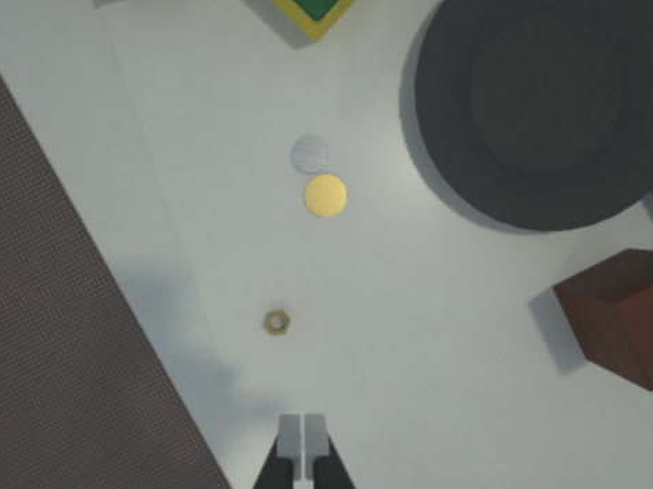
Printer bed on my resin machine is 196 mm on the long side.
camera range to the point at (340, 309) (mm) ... 241
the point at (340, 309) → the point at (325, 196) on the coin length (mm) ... 65
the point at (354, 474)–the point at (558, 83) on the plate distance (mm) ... 250
